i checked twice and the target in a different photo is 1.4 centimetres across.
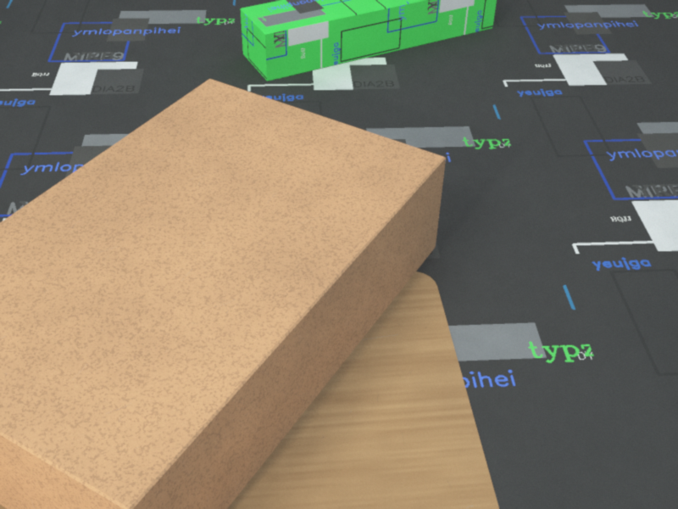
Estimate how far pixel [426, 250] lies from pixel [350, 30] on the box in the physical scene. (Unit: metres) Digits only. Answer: 0.218
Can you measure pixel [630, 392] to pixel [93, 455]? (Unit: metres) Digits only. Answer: 0.234
